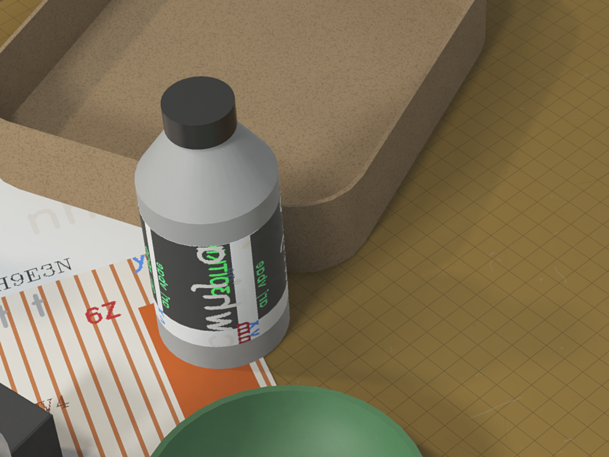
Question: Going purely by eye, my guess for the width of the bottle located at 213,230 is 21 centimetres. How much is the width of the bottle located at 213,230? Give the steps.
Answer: Depth ≈ 72.2 cm
Endpoints: (142, 228), (282, 216)
Span in the image = √((282 - 142)² + (228 - 216)²) = 141 px
Focal length ≈ 1720 px
True span = depth × span in the image / focal length = 72.2 × 141 / 1720 = 5.9 cm
